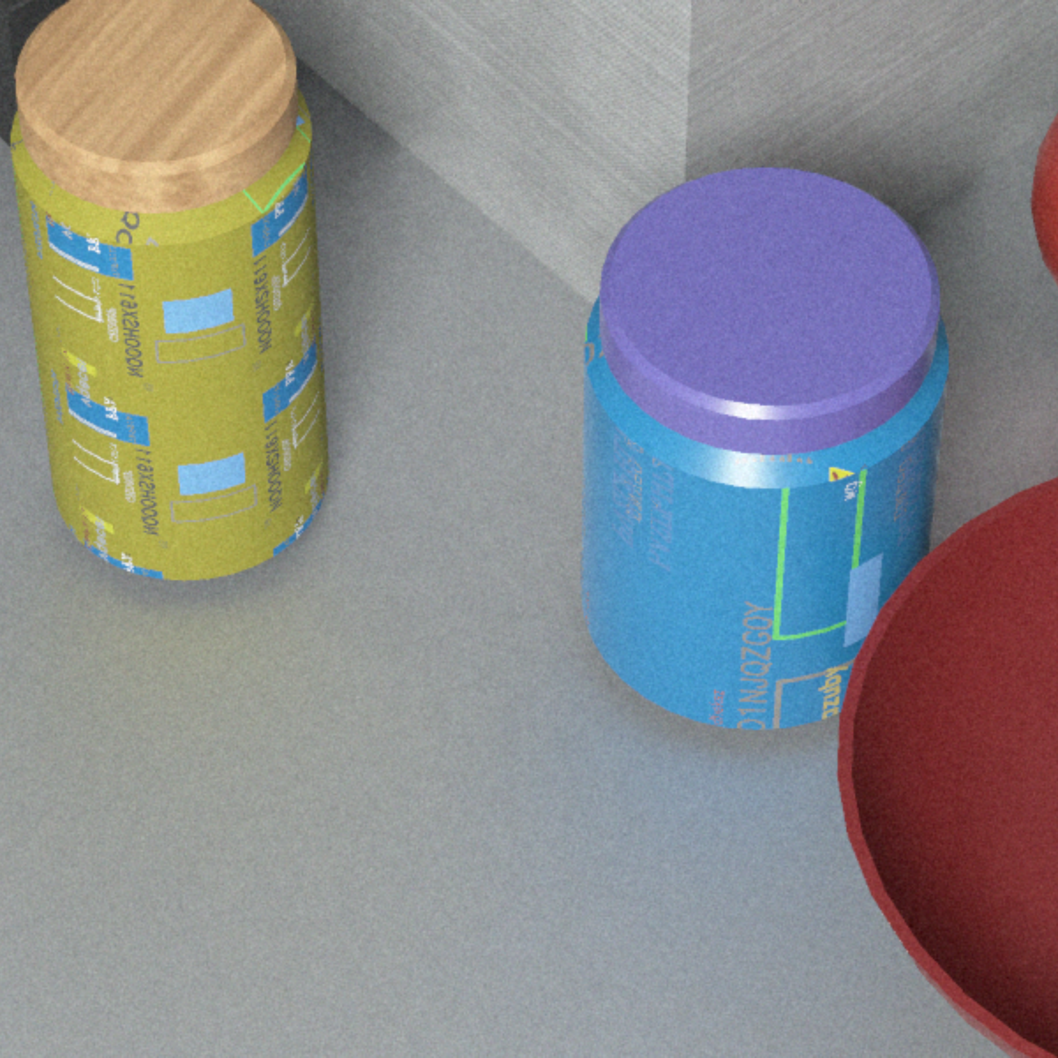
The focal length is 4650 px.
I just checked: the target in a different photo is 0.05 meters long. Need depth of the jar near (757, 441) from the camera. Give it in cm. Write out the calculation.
Actual size ≈ 12.4 cm
Endpoints: (760, 729), (769, 168)
Size in the image = √((769 - 760)² + (729 - 168)²) = 561 px
Depth = focal length × actual size / size in the image = 4650 × 12.4 / 561 = 102.8 cm
